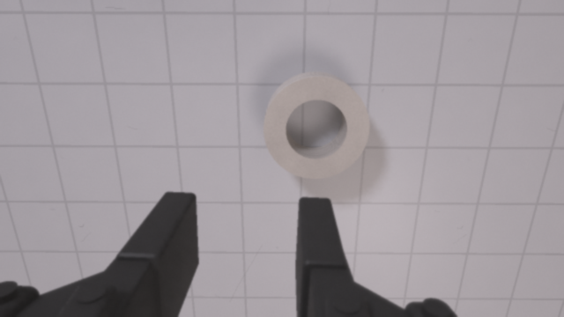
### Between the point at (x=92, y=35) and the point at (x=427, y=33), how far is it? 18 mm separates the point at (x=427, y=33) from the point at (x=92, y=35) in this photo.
It looks closer to 17.6 centimeters, so I'd double-check that 18 mm.

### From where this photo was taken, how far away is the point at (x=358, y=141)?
19.6 centimeters

